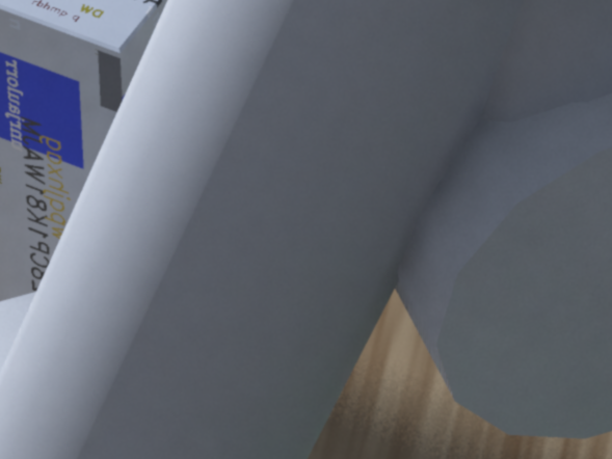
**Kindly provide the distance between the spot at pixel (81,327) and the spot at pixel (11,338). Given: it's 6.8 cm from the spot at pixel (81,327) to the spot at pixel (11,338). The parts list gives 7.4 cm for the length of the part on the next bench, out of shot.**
6.8 cm

